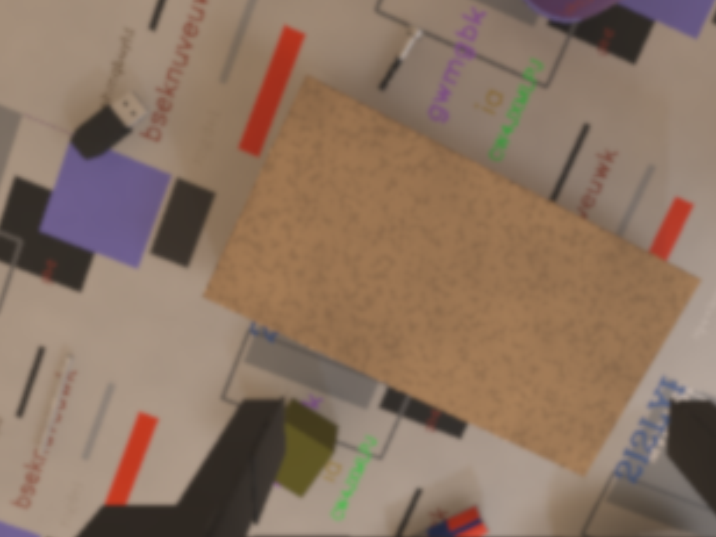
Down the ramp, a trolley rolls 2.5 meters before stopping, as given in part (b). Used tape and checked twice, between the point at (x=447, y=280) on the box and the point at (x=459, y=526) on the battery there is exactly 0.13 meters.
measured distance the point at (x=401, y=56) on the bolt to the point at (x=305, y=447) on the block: 0.176 meters
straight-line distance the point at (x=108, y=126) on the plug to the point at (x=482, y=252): 0.169 meters
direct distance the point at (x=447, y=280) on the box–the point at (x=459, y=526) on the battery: 0.13 meters
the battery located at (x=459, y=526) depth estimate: 0.311 meters
